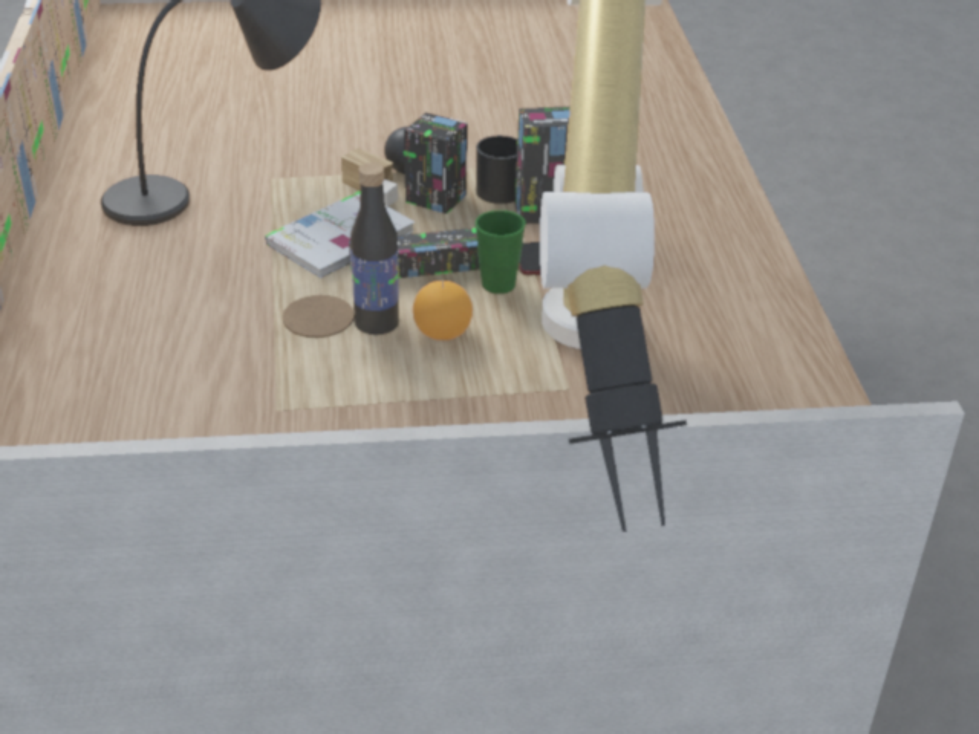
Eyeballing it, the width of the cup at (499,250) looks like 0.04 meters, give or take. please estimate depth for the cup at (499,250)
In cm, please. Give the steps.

Physical span ≈ 5.7 cm
Endpoints: (478, 252), (520, 252)
Span in pixels = 520 - 478 = 42 px
Focal length ≈ 1360 px
Depth = focal length · physical span / span in pixels = 1360 · 5.7 / 42 = 184.6 cm
